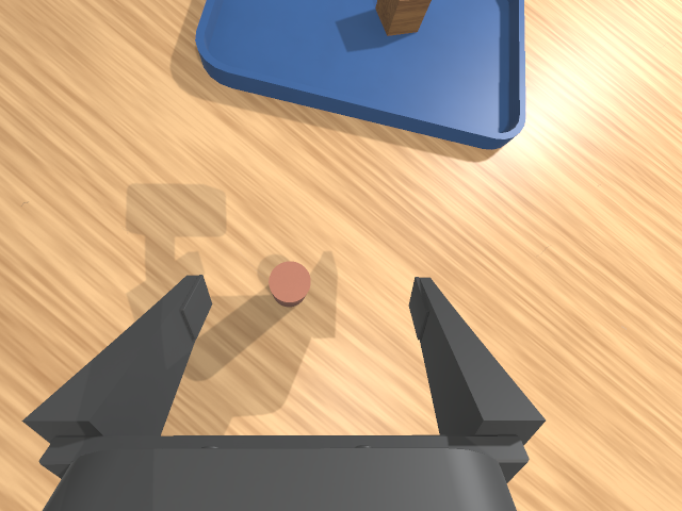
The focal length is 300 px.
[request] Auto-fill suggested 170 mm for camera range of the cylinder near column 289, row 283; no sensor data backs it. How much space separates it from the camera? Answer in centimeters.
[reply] 19
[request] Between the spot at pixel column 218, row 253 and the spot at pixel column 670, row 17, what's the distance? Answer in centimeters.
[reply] 62.5
